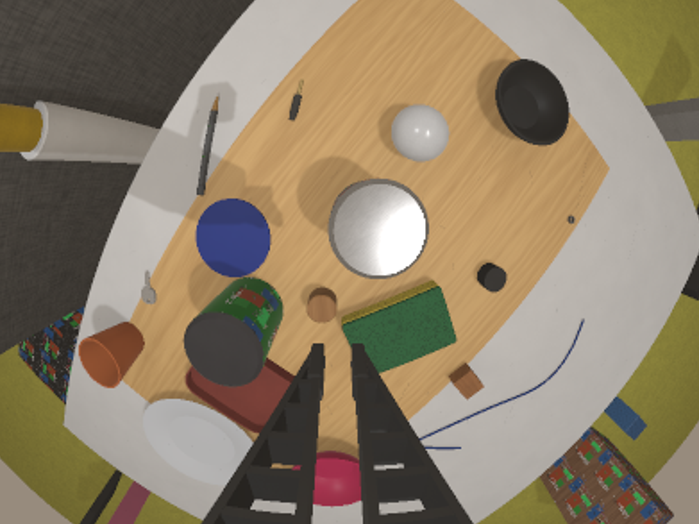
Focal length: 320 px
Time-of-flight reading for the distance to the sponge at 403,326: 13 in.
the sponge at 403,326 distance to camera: 13 in
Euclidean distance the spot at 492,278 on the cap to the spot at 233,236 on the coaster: 11.4 in
